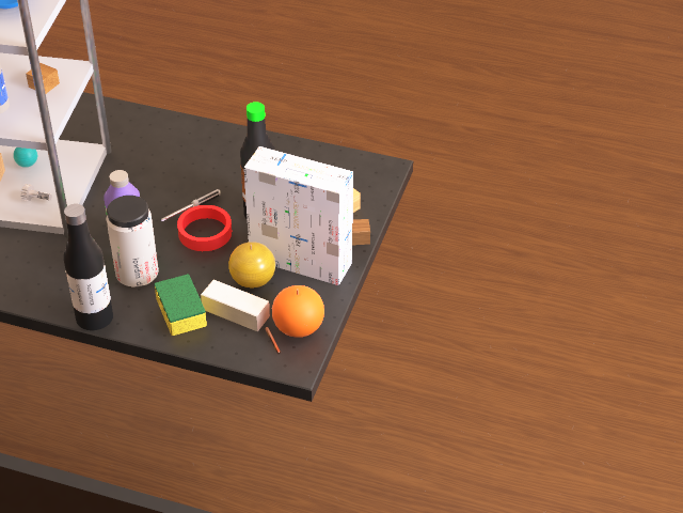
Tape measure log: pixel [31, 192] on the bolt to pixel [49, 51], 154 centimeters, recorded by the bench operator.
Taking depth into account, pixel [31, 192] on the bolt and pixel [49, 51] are 154 centimeters apart.
